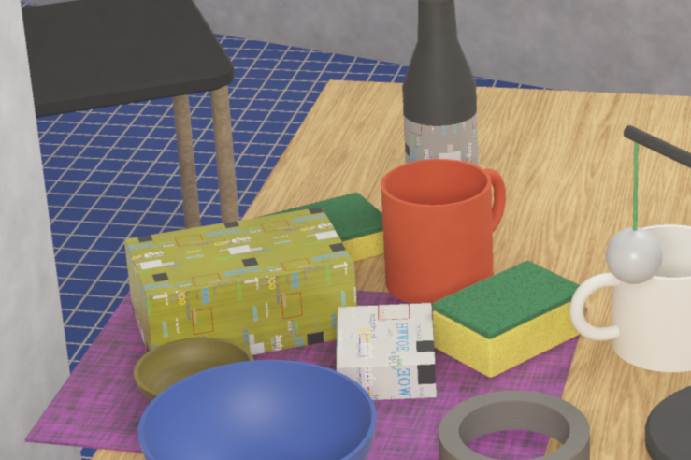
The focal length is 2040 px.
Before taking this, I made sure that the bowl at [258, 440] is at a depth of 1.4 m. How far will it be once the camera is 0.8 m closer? 0.6 m.
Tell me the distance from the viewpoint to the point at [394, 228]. About 1.57 m.
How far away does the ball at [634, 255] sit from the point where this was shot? About 1.39 m.
